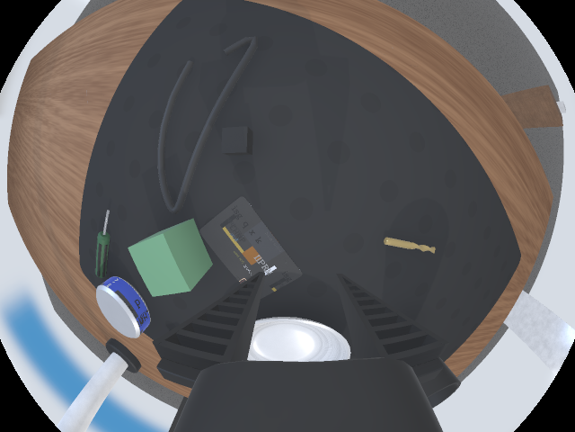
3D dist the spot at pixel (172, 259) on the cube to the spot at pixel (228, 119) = 5 inches.
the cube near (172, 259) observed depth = 5 inches.
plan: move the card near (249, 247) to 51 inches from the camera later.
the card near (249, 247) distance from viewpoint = 6 inches.
